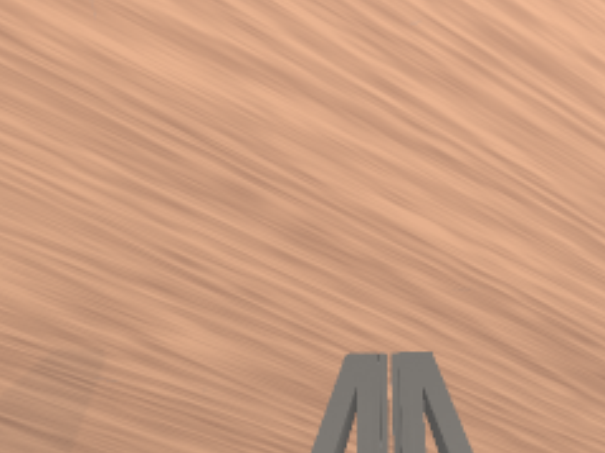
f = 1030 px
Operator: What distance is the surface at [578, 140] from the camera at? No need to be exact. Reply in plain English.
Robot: It's about 27 centimetres away.
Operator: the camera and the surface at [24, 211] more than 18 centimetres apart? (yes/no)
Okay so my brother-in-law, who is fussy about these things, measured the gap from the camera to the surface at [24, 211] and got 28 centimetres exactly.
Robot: Yes
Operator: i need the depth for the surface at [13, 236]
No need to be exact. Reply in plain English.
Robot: The camera is 29 centimetres from the surface at [13, 236].
